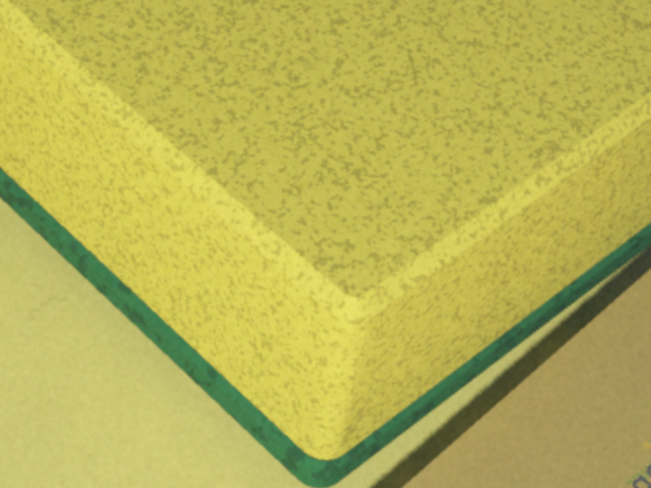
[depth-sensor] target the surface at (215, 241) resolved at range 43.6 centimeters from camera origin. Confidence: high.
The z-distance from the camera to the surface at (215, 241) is 43.6 centimeters.
